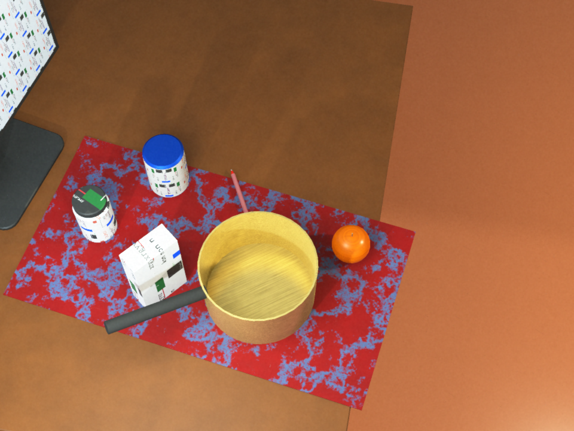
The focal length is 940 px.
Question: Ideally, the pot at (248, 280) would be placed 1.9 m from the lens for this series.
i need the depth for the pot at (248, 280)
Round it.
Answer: I'd say 1.7 m.

